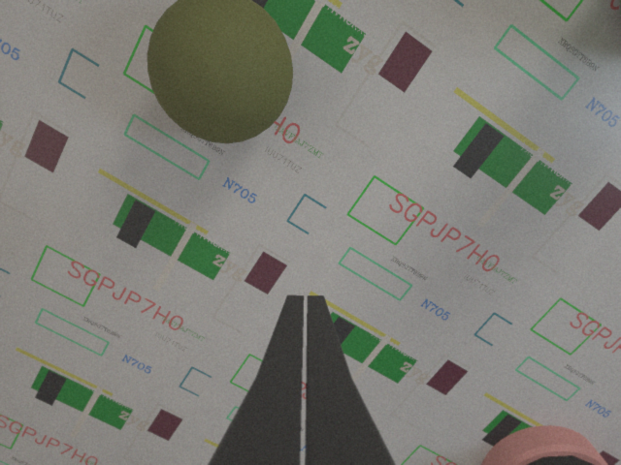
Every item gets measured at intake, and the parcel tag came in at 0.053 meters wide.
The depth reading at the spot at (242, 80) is 0.162 meters.
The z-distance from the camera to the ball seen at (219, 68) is 0.157 meters.
